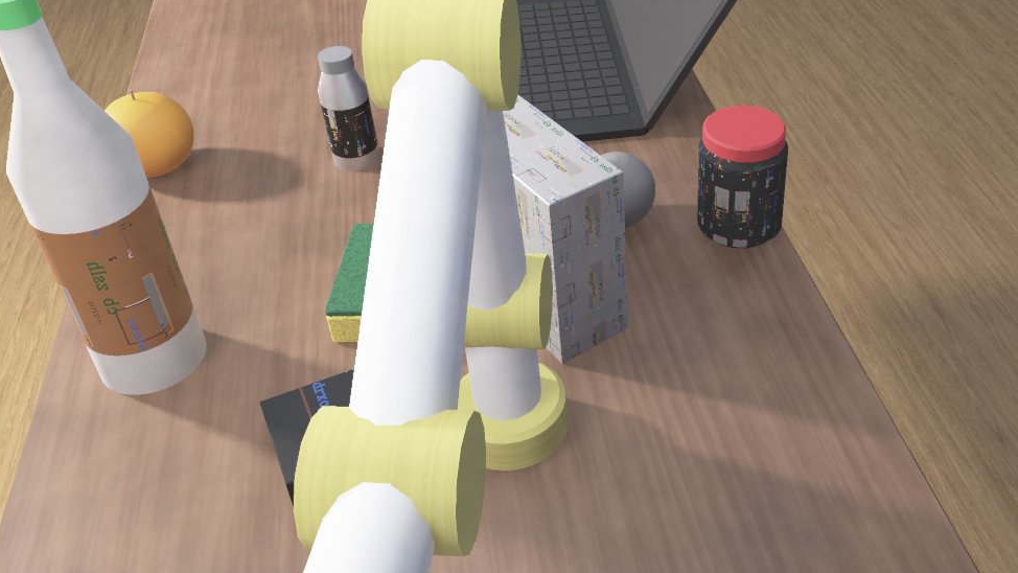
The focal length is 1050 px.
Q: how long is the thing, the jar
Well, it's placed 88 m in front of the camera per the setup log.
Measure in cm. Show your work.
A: 88 m can't be right, so I'll go by the picture.
Distance ~ 87.9 cm
Edges: (741, 247), (744, 106)
Size in the image = sqrt((744 - 741)**2 + (247 - 106)**2) = 141 px
Physical size = distance * size in the image / focal length = 87.9 * 141 / 1050 = 11.8 cm
